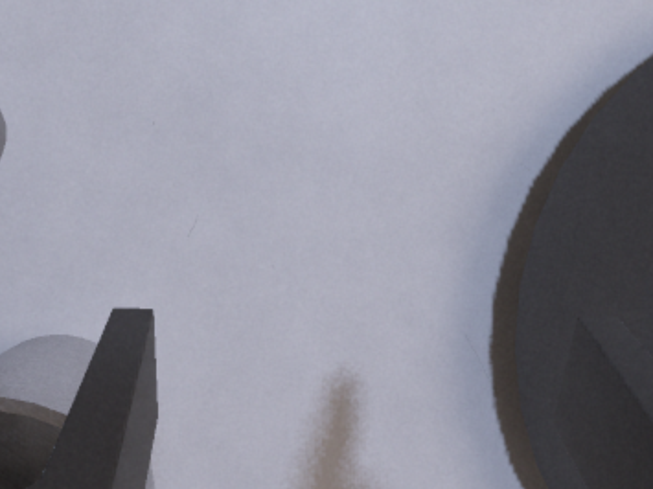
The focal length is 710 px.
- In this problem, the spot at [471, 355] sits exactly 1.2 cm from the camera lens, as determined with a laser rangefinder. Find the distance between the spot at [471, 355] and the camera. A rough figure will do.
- It looks closer to 25 cm, so I'd double-check that 1.2 cm.
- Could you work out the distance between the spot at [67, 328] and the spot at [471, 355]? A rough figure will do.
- Approx. 13 cm
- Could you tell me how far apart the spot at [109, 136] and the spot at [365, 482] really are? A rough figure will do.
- Approx. 14 cm
